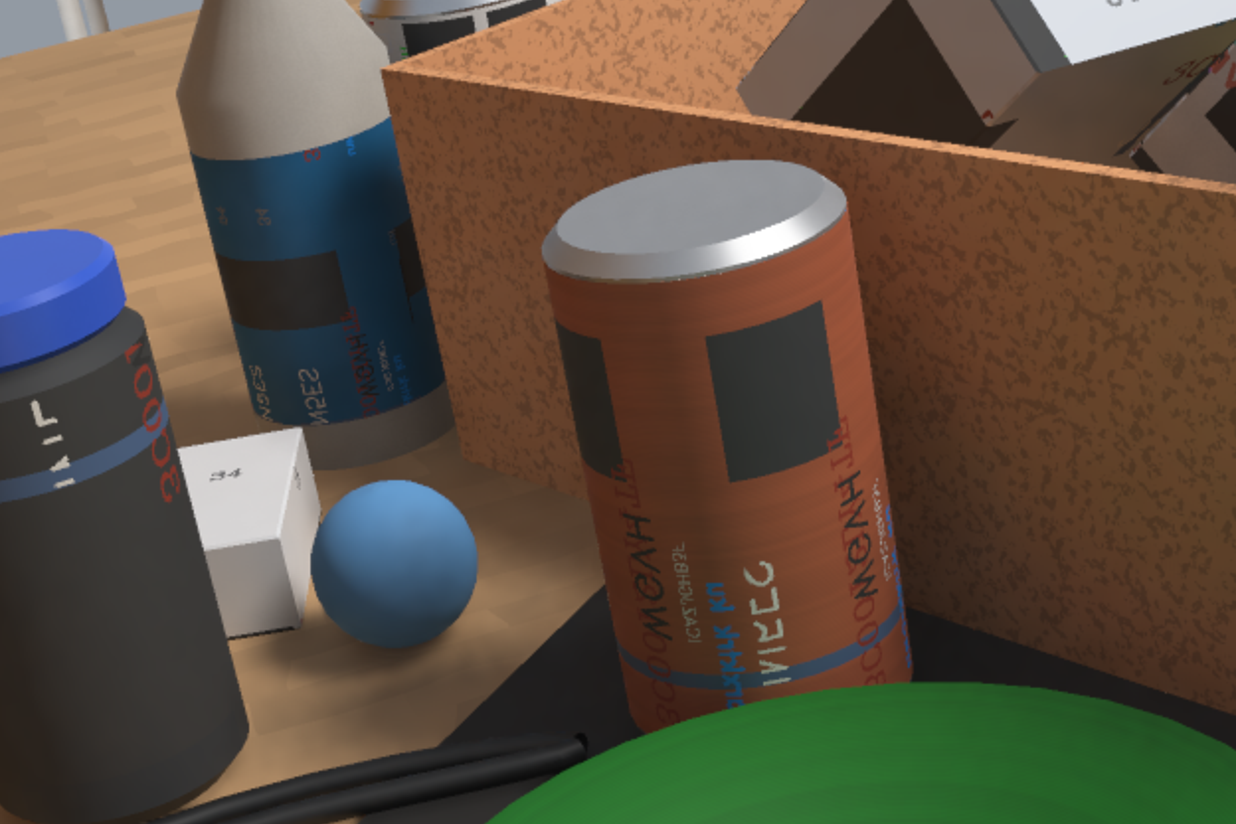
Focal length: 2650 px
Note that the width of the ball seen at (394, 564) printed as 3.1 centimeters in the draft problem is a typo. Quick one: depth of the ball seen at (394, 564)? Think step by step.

Actual size ≈ 4.1 cm
Edge pixels: (311, 564), (475, 564)
Apparent size = 475 − 311 = 164 px
Depth = focal length × actual size / apparent size = 2650 × 4.1 / 164 = 66.2 cm
